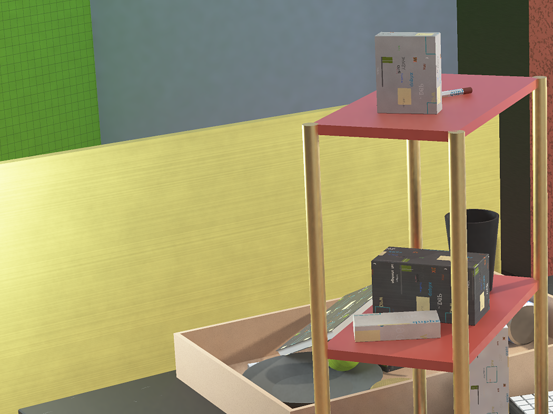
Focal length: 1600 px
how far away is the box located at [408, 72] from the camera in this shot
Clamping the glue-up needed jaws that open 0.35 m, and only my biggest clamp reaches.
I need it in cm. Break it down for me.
True size ≈ 7.5 cm
Edge pixels: (376, 74), (440, 72)
Size in the image = √((440 − 376)² + (74 − 72)²) = 64 px
Distance from the camera = focal length × true size / size in the image = 1600 × 7.5 / 64 = 187.5 cm
